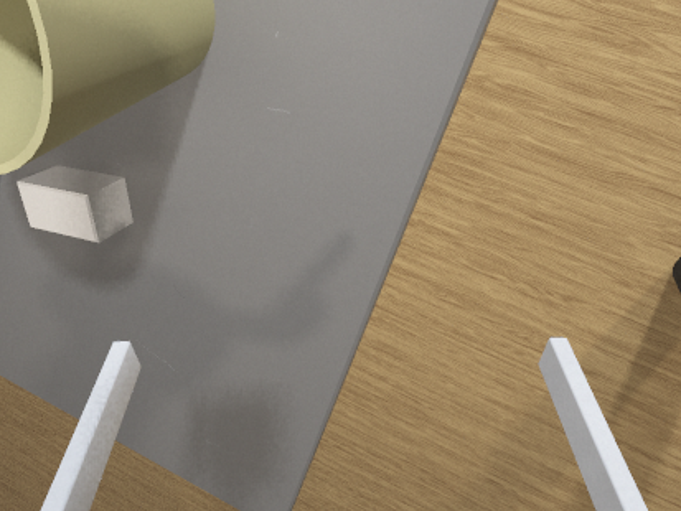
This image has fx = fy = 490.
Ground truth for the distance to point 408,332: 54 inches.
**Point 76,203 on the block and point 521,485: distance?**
I get 62 inches.

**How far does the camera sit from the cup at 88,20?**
6.2 inches from the camera.

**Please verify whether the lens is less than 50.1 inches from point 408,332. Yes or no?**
No

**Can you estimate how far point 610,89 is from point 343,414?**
I get 47.2 inches.

